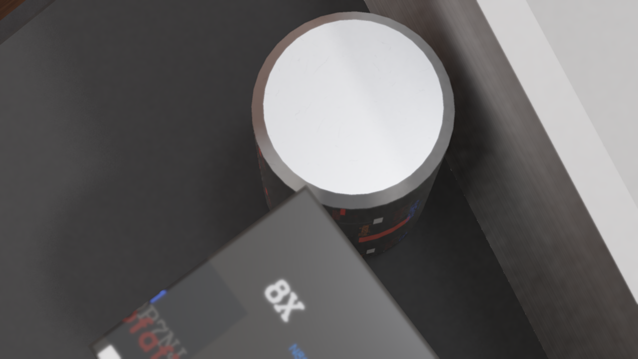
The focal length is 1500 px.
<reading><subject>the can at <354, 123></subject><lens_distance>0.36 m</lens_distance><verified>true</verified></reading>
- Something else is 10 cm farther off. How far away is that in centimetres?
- 46 cm.
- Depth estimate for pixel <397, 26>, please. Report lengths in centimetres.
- 36.7 cm.
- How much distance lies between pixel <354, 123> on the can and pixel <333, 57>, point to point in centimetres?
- 1.7 cm.
